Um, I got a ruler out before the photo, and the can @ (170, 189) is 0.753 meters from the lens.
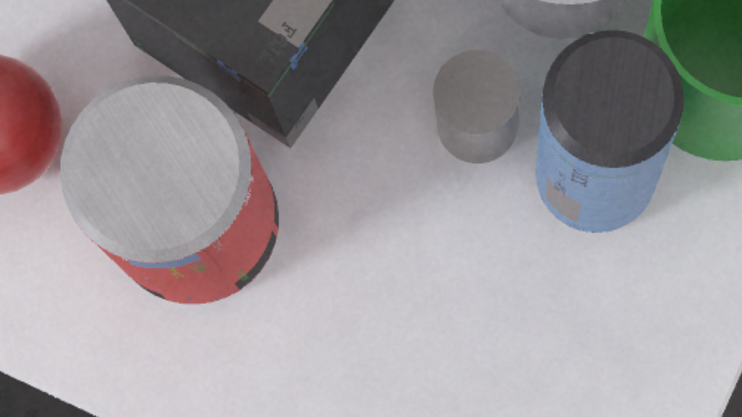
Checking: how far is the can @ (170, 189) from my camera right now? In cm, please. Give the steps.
Depth ≈ 75.3 cm (from the question)
Answer: 75.3 cm
